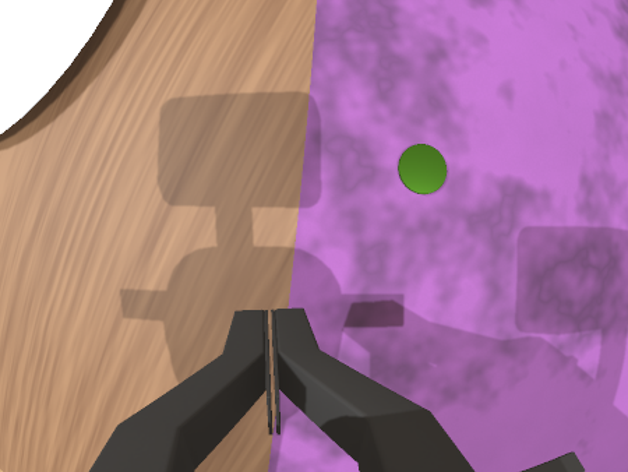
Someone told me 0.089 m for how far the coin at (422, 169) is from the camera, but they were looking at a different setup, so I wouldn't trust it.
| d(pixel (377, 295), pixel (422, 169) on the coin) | 0.052 m. |
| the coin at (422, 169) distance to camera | 0.142 m. |
